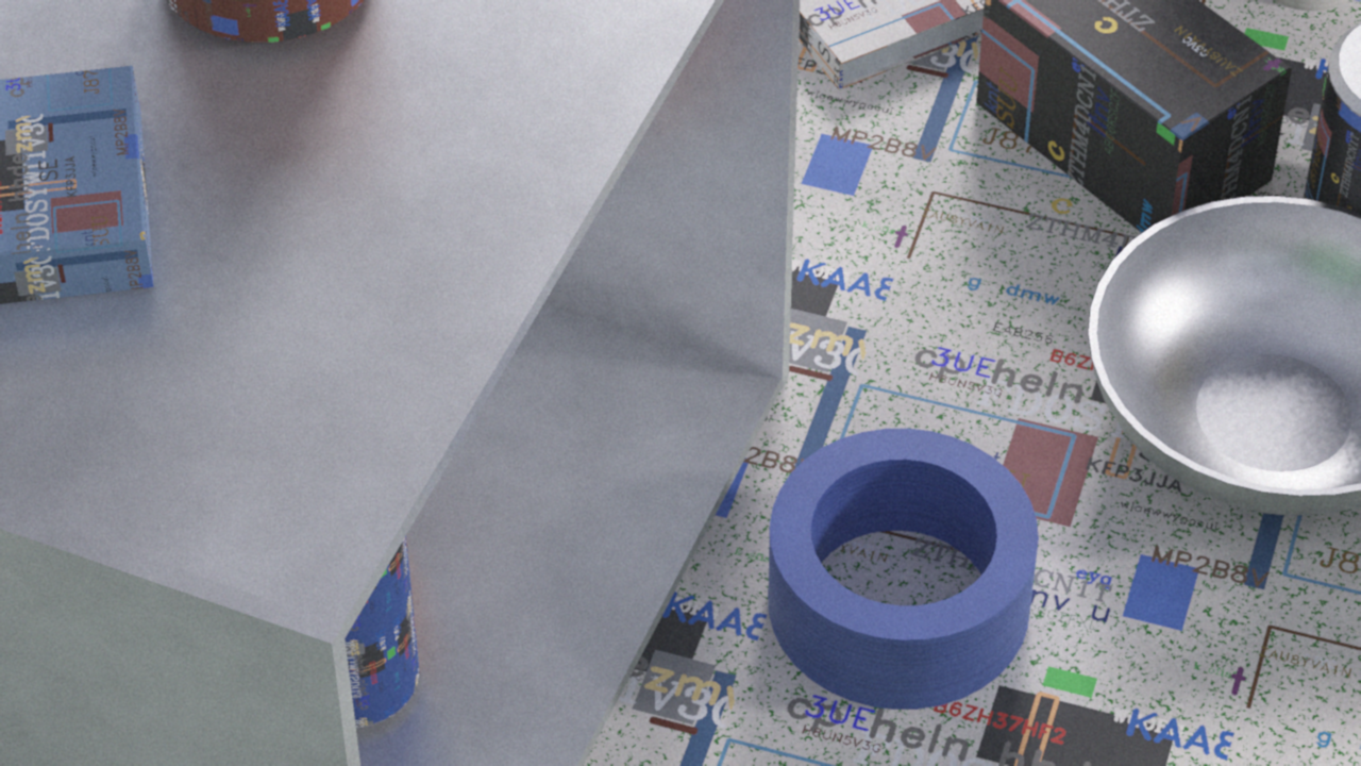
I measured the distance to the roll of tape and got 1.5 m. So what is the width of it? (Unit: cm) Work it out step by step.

Distance ≈ 150.0 cm (given)
Edge pixels: (769, 553), (1032, 584)
Apparent size = sqrt((1032 - 769)^2 + (584 - 553)^2) = 265 px
Focal length ≈ 3590 px
Real size = distance * apparent size / focal length = 150.0 * 265 / 3590 = 11.1 cm
